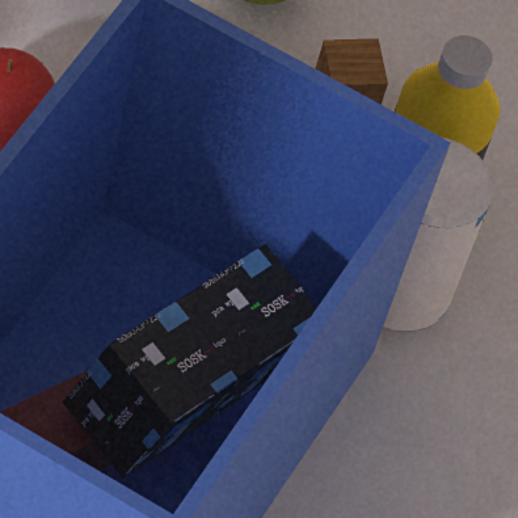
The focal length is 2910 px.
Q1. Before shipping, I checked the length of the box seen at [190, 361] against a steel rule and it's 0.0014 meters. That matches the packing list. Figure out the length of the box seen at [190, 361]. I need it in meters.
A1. That 0.0014 meters doesn't fit this picture. I'd estimate 0.15 meters.

